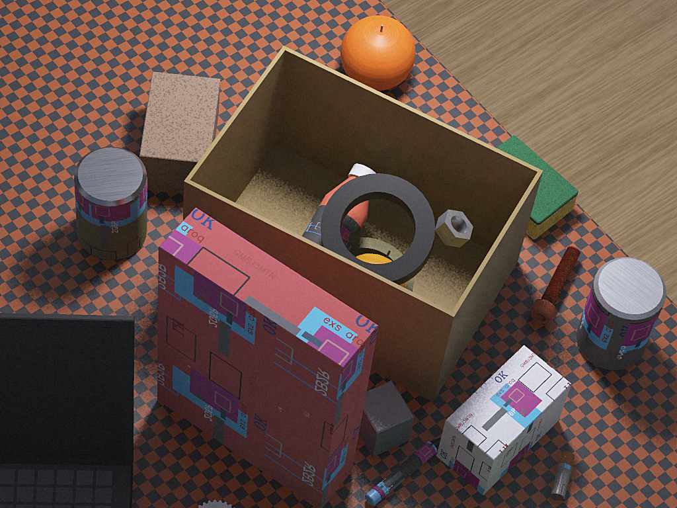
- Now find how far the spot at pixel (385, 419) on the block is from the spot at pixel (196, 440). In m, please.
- 0.19 m
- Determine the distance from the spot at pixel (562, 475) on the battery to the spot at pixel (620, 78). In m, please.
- 1.39 m
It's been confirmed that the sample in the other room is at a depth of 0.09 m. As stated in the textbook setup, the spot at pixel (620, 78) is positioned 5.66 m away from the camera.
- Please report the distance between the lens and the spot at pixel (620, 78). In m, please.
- 5.66 m
